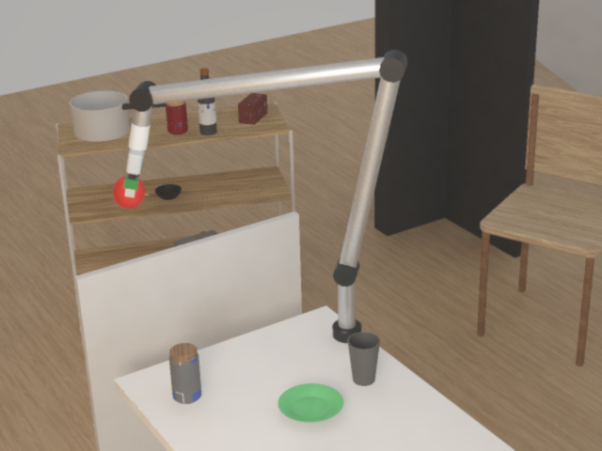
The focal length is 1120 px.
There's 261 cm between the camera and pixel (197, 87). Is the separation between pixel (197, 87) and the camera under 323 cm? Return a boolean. True
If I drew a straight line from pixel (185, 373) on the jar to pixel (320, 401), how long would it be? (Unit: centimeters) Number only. 32
